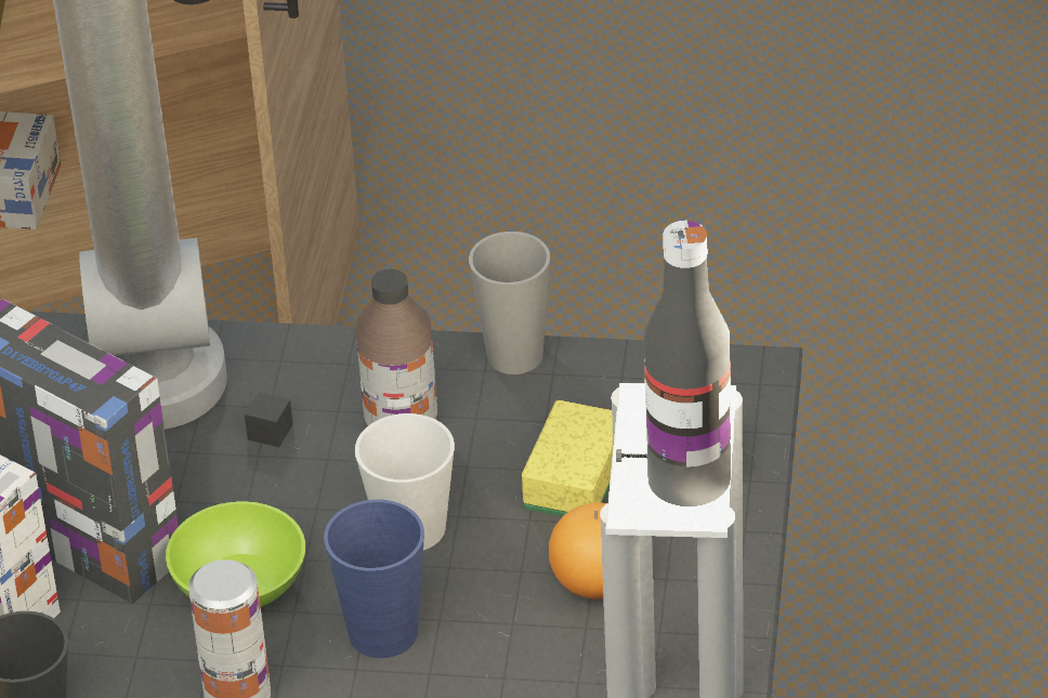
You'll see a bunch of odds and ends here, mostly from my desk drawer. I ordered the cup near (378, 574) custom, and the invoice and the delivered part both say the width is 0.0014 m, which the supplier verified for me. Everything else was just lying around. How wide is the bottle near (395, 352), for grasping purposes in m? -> 0.06 m.
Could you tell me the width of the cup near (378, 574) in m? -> Roughly 0.07 m. The 0.0014 m figure must have the wrong number or unit.
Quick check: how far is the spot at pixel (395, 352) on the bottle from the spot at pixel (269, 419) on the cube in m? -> 0.14 m.
